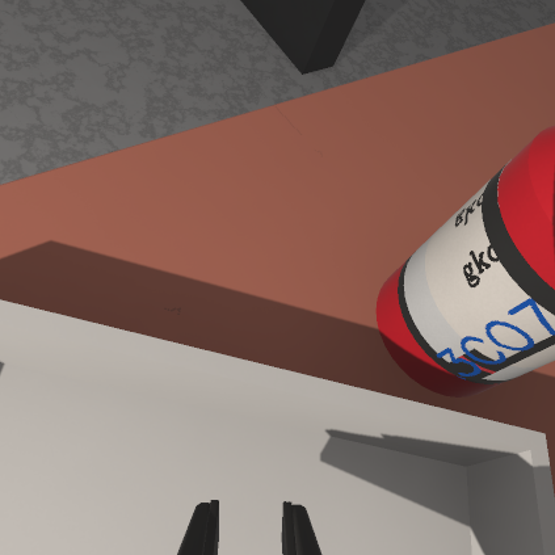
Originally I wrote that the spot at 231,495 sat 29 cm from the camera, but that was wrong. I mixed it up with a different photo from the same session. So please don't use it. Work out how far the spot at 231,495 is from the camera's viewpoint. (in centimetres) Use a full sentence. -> The distance from the camera to the spot at 231,495 is 13.2 cm.
